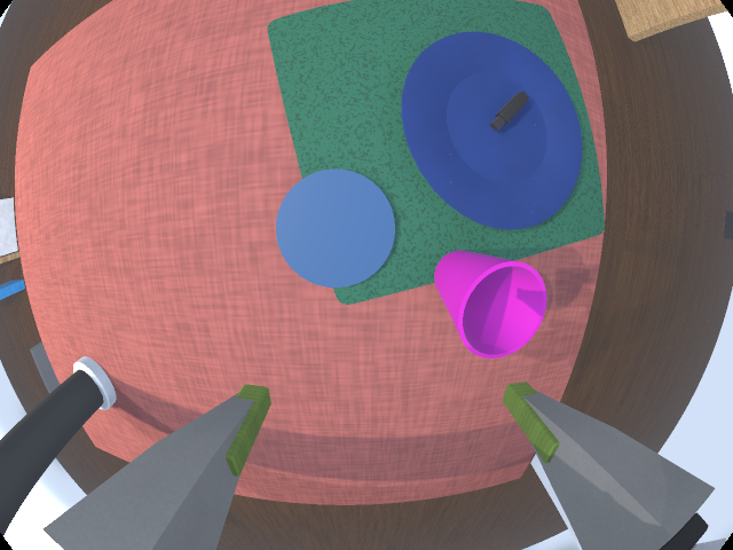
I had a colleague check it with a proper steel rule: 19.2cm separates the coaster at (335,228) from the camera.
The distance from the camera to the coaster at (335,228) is 19.2cm.
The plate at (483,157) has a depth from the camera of 18.2cm.
